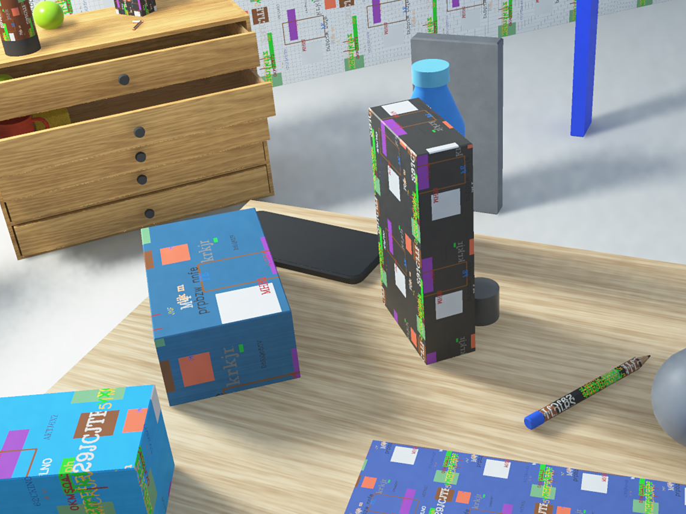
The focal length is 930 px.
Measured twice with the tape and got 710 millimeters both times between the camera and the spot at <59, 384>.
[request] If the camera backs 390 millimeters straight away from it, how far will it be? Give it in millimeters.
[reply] 1100 millimeters
